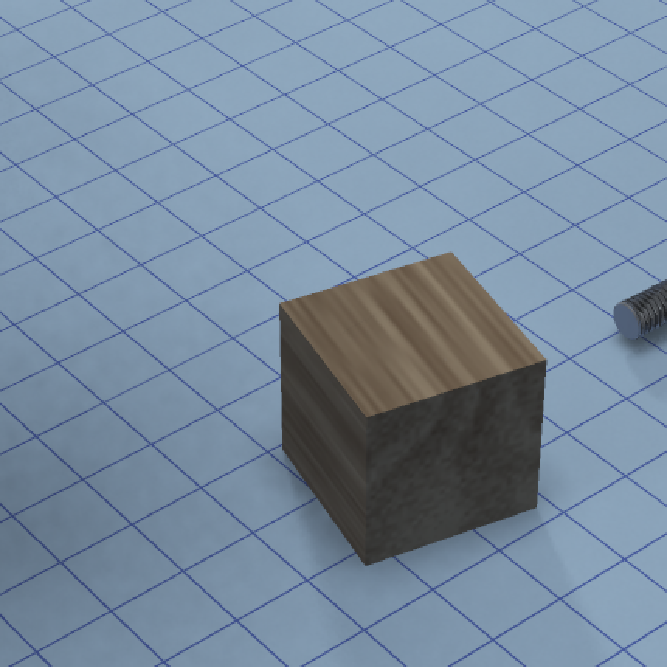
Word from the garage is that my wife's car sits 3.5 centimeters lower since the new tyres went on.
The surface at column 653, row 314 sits 47 centimeters from the camera.
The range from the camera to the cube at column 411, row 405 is 41 centimeters.
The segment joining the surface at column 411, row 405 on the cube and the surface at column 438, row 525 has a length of 3 centimeters.
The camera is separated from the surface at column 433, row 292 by 44 centimeters.
